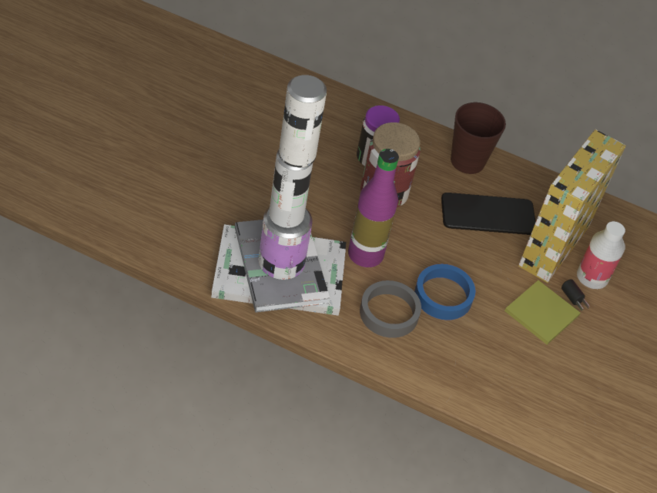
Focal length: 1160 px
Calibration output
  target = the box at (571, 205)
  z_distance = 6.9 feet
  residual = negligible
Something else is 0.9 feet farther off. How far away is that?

7.8 feet

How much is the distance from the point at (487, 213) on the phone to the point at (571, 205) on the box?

around 0.9 feet

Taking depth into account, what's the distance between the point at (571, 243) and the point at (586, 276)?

around 0.2 feet

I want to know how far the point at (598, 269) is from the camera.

around 7.3 feet

